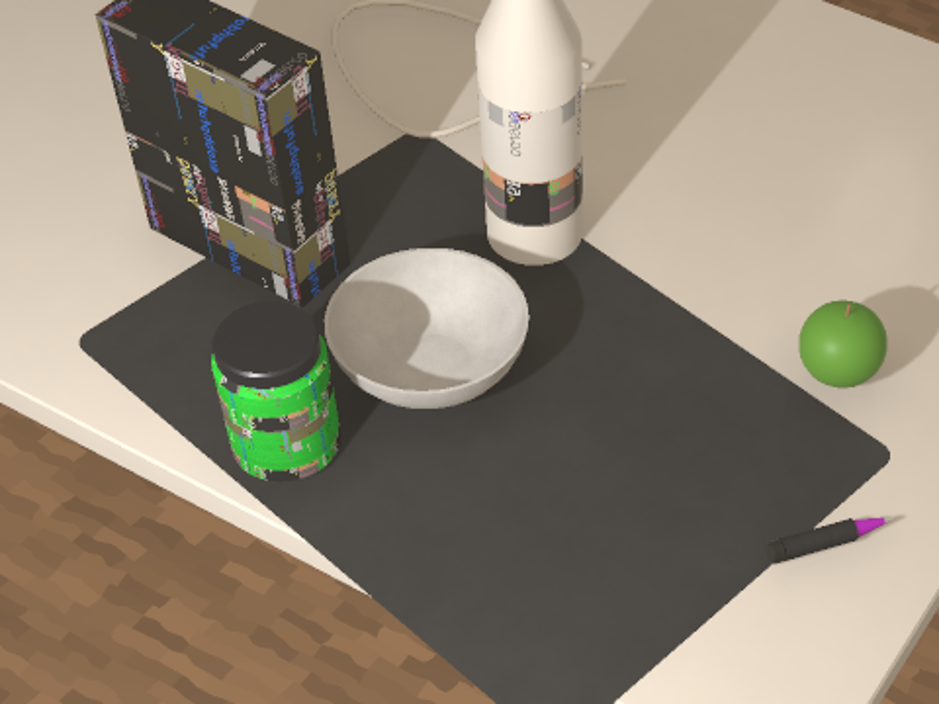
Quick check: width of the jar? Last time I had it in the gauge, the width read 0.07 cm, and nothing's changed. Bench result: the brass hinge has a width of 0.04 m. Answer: It looks closer to 0.07 m, so I'd double-check that 0.07 cm.
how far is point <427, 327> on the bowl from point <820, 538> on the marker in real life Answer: 0.35 m.
